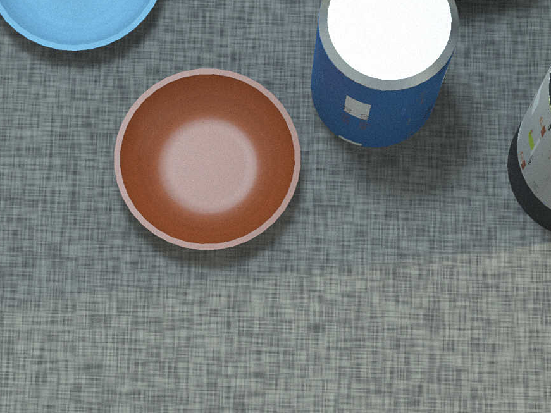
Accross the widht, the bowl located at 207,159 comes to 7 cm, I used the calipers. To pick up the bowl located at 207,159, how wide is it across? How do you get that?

True size = 7.0 cm (as stated)
Answer: 7.0 cm
